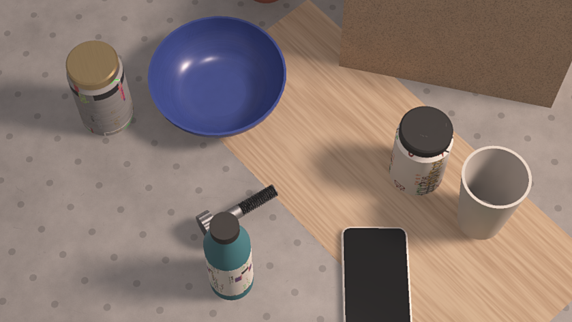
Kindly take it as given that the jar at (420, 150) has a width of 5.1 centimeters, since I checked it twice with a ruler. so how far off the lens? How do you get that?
True span = 5.1 cm (from the question)
Opposite edges: (393, 143), (448, 157)
Span in pixels = √((448 - 393)² + (157 - 143)²) = 57 px
Focal length ≈ 1060 px
Distance = focal length × true span / span in pixels = 1060 × 5.1 / 57 = 94.8 cm
